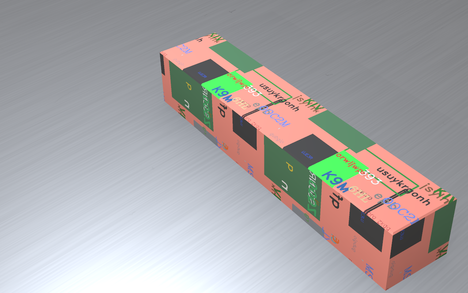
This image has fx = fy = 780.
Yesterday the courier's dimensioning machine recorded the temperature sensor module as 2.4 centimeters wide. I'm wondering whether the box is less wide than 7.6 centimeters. Yes.
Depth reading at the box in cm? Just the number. 39.7
